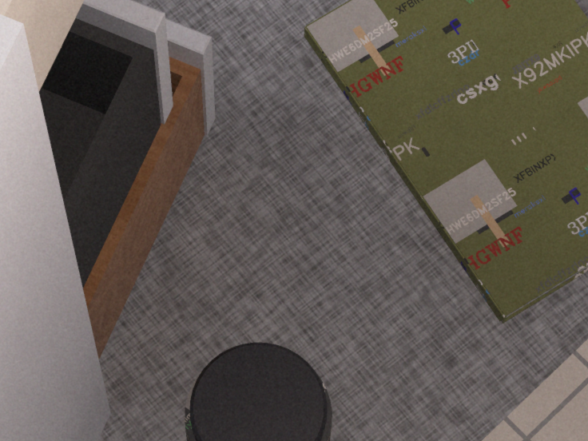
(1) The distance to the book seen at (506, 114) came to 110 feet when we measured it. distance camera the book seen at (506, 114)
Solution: I think there's been a mix-up: it looks like 5.2 feet, not 110 feet.
